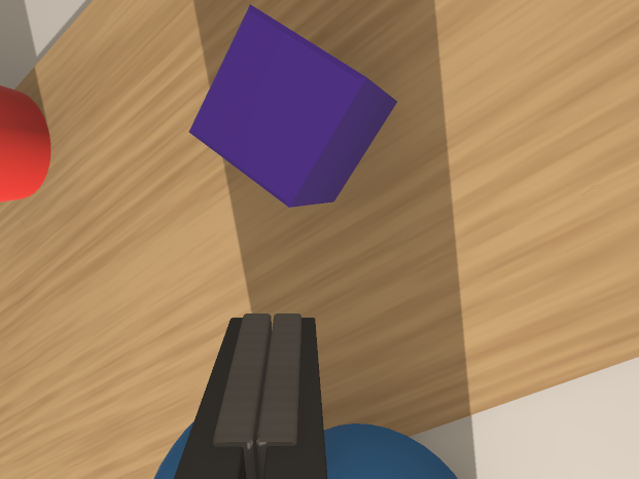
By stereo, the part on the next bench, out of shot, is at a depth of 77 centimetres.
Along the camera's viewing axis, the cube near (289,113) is 11.8 centimetres out.
